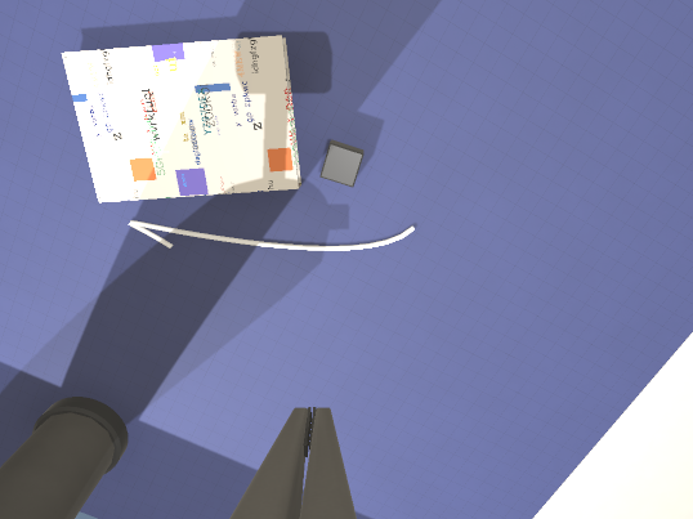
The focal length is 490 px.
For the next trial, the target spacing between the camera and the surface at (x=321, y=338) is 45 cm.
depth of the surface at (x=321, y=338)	48 cm.
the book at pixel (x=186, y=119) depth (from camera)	40 cm.
